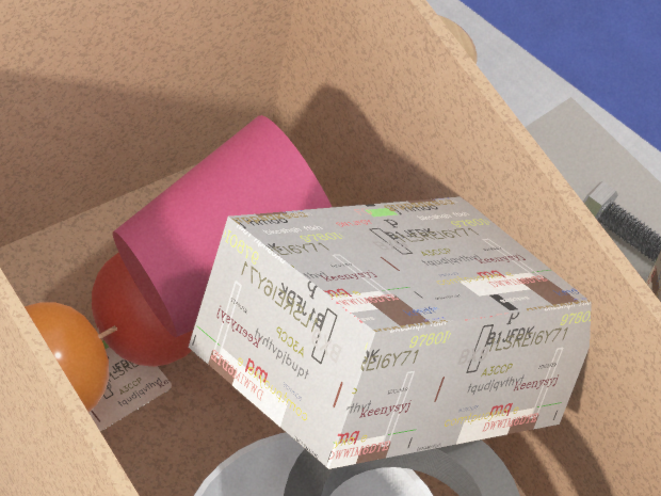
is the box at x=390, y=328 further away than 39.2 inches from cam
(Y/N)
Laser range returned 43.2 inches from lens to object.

Y

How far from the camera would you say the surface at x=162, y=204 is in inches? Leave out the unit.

50.3

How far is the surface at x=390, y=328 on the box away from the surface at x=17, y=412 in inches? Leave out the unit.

8.6

